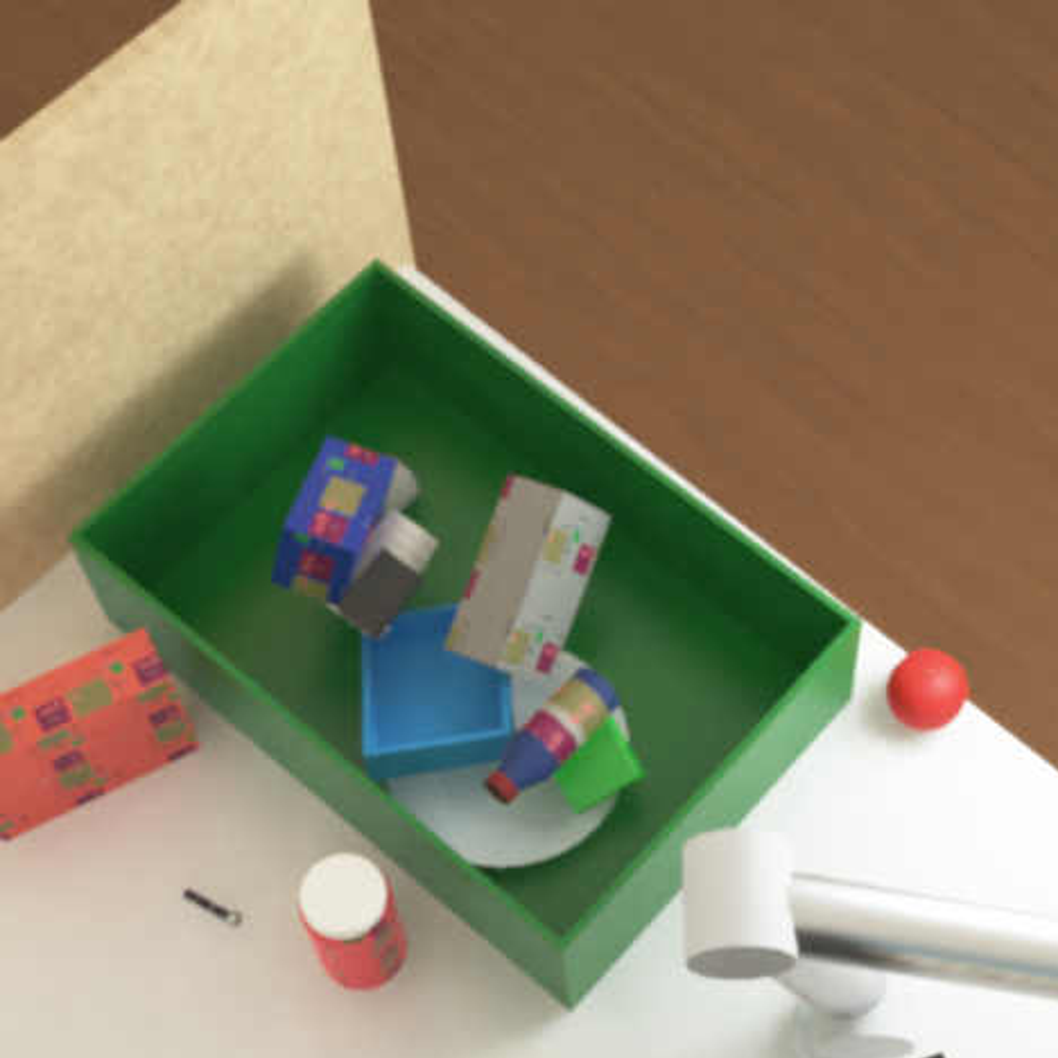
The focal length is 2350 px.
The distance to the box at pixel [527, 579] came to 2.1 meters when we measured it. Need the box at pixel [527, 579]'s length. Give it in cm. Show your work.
Depth = 210.0 cm (as stated)
Edges: (496, 665), (561, 491)
Span in the image = sqrt((561 - 496)^2 + (665 - 491)^2) = 186 px
Physical span = depth * span in the image / focal length = 210.0 * 186 / 2350 = 16.6 cm
